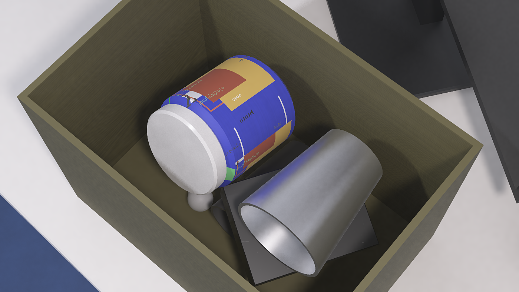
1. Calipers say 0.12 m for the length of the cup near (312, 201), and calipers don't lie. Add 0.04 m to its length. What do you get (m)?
0.16 m
